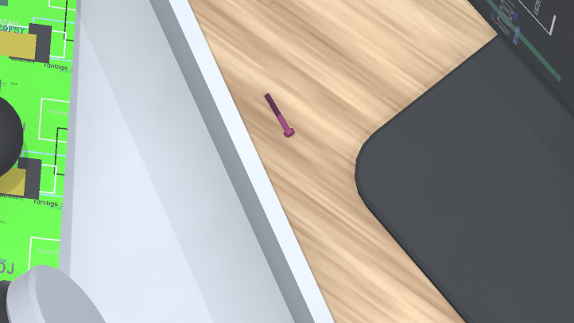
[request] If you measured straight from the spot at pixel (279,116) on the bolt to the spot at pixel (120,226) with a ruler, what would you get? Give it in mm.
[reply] roughly 95 mm
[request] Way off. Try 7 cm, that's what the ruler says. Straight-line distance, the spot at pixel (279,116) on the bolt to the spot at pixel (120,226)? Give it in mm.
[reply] 70 mm
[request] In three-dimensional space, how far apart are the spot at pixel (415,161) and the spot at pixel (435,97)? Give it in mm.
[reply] roughly 25 mm
